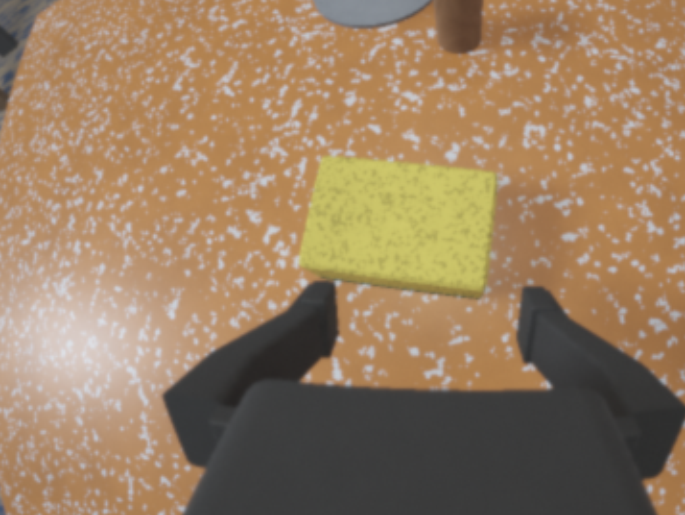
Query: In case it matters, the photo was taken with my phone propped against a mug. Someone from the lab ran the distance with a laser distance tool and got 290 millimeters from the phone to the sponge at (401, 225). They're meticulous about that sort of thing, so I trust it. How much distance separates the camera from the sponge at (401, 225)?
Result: 290 millimeters
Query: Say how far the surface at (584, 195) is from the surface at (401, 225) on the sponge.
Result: 153 millimeters
